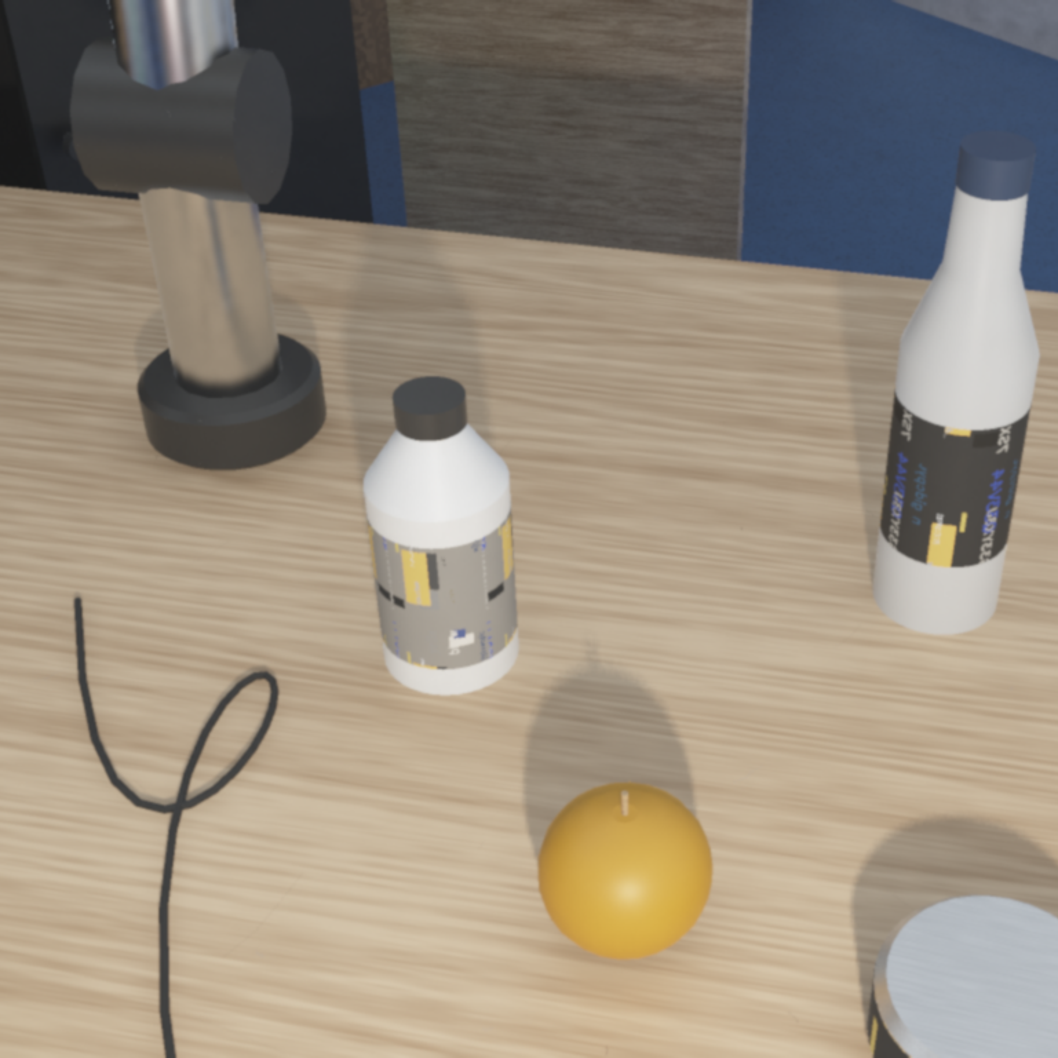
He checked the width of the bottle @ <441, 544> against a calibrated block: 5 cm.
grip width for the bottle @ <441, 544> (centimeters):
5
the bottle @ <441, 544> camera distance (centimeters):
57
